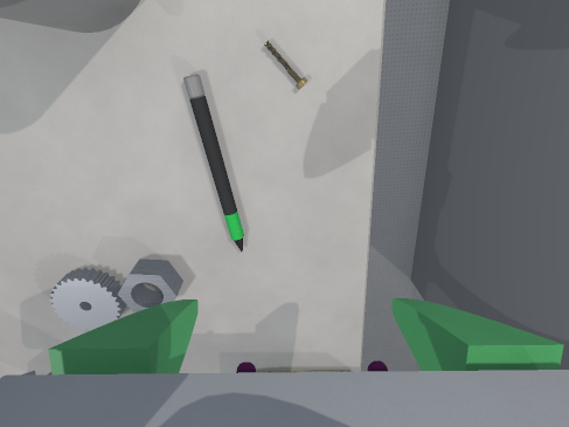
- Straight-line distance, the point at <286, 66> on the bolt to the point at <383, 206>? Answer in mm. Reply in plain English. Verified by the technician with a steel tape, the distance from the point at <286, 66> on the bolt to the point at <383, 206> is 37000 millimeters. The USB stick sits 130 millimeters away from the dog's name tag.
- It looks closer to 775 millimeters, so I'd double-check that 37000 millimeters.
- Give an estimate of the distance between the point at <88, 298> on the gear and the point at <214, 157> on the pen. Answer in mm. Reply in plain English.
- Roughly 155 millimeters.
